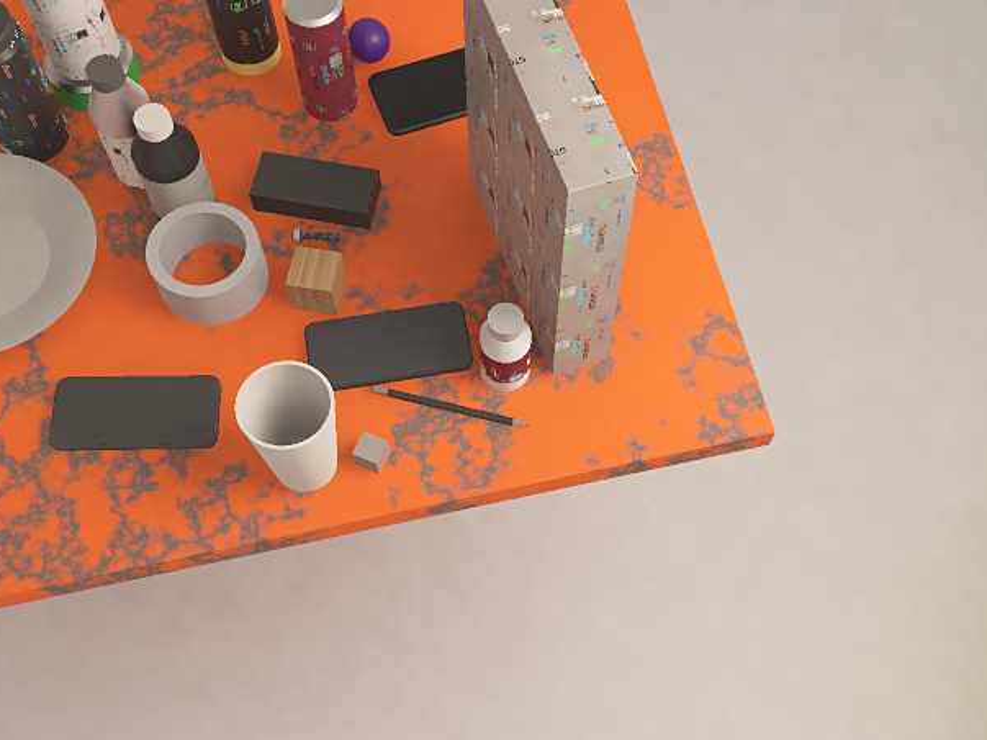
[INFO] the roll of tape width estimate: 0.096 meters.
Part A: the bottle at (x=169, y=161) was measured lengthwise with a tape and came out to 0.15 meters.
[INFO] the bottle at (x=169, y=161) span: 0.15 meters.
